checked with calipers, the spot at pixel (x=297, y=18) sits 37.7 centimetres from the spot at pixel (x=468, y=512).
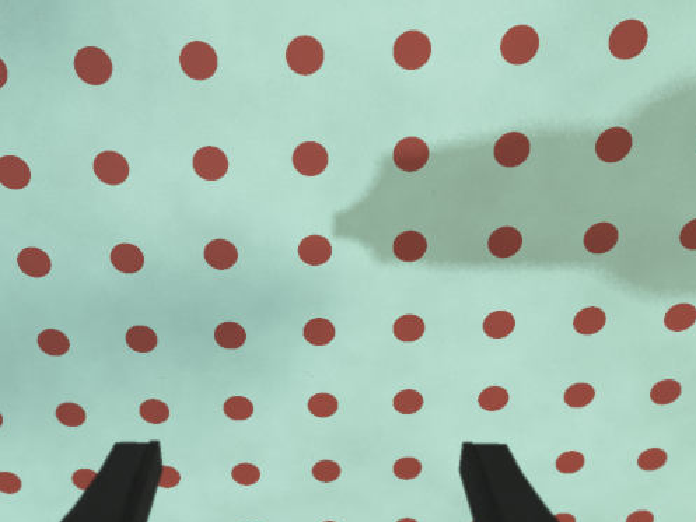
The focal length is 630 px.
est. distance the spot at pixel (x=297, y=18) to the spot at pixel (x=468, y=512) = 37.7 centimetres
